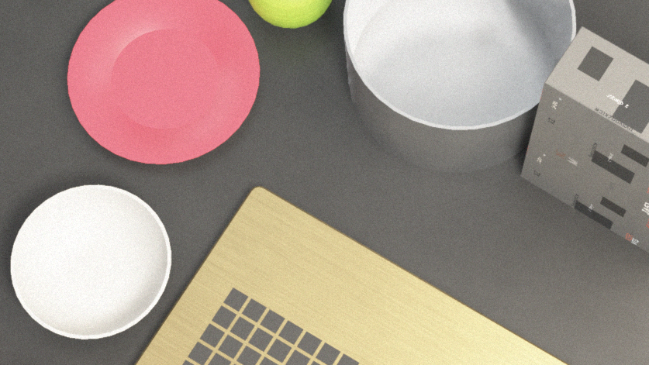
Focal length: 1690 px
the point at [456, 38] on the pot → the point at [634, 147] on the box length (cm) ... 29
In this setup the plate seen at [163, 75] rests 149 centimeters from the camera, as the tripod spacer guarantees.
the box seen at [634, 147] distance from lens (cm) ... 126
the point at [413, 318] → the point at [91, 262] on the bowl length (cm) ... 28
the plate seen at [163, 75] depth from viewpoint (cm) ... 149
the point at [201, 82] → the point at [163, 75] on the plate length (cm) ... 3
